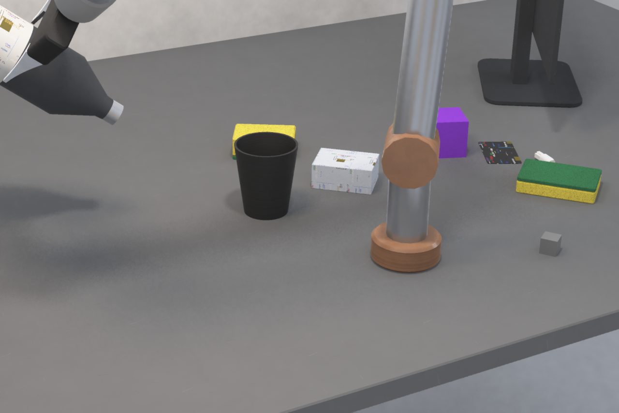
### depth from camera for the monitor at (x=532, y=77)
225 cm

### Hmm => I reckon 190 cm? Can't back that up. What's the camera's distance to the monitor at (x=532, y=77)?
225 cm

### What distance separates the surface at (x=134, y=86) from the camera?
220 cm

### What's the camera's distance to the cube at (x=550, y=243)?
165 cm

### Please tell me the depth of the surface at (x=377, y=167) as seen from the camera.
186 cm

